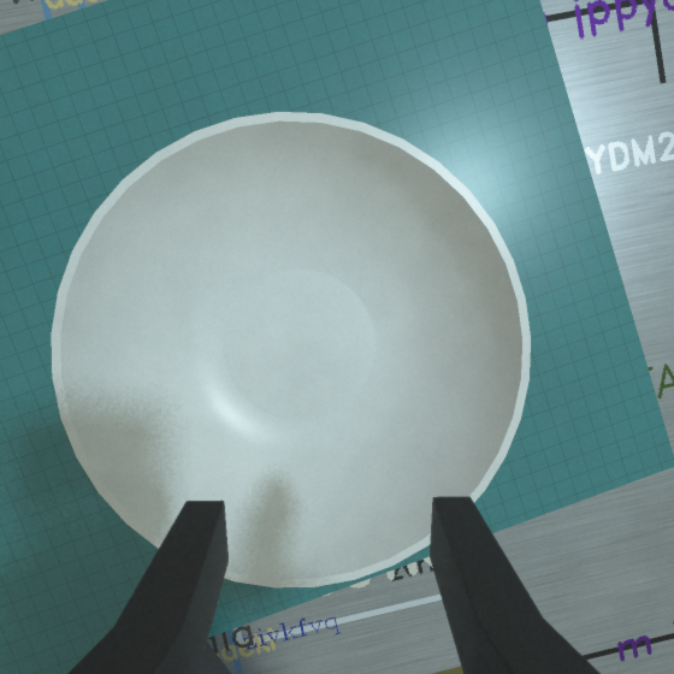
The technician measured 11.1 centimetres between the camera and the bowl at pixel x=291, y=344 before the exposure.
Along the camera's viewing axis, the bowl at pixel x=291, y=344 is 11.1 centimetres out.
